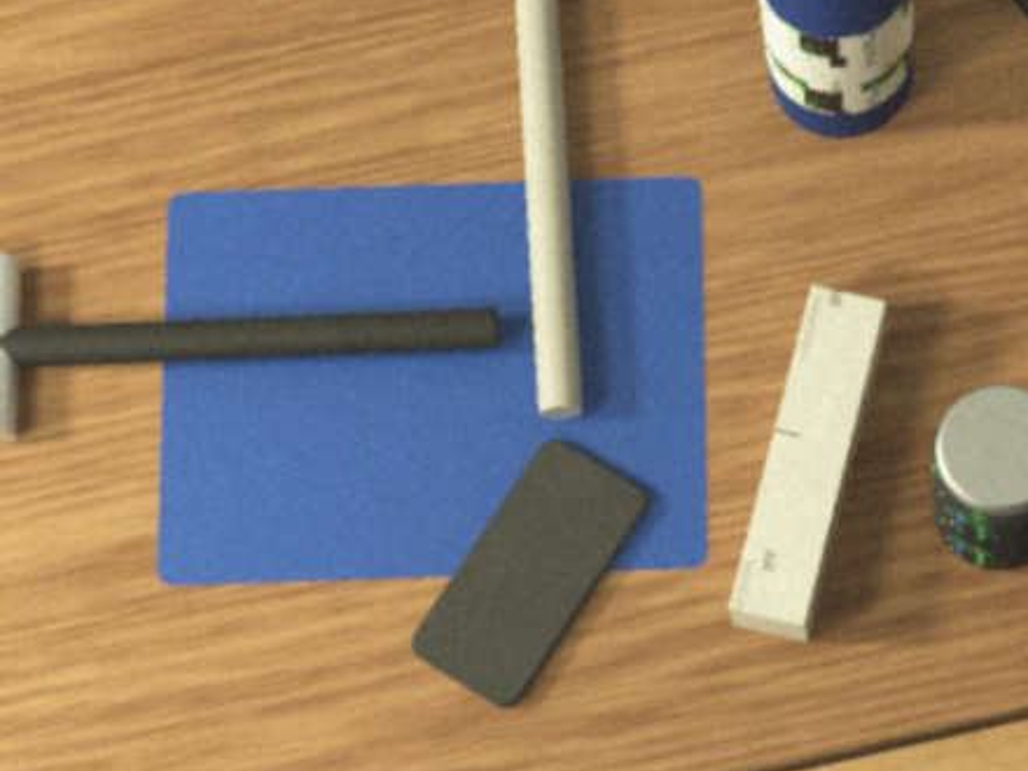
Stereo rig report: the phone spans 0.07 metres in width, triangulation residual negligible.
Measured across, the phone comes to 0.07 metres.
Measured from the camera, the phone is 2.09 metres away.
